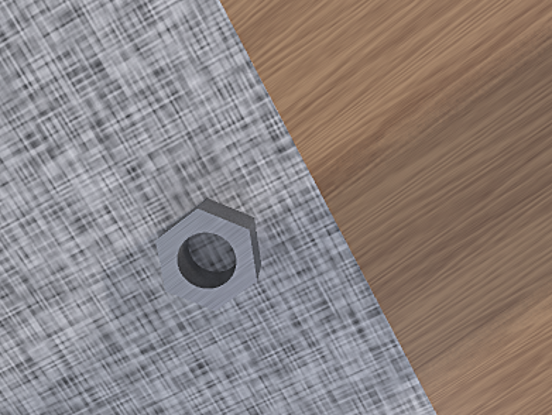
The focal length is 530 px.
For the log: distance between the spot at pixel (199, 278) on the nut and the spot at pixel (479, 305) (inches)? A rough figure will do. approx 5 in
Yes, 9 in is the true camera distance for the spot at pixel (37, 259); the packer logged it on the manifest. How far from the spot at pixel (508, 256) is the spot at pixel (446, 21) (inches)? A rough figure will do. Straight line: 4 in.
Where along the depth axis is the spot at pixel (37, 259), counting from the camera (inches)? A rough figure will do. It's 9 in away.
